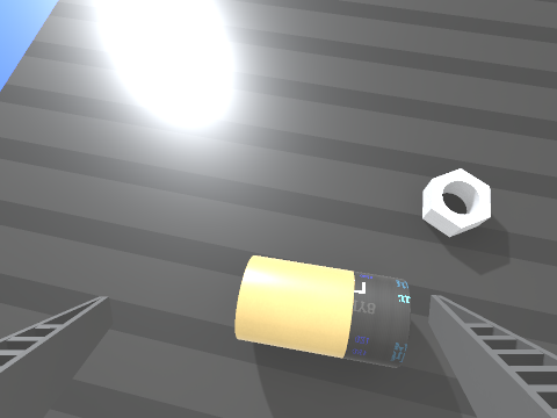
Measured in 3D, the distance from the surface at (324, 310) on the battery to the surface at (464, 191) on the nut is 93 mm.
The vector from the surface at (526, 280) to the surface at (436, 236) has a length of 42 mm.
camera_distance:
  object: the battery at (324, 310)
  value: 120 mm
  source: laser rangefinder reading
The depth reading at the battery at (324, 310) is 120 mm.
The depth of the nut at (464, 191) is 159 mm.
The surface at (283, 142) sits 183 mm from the camera.
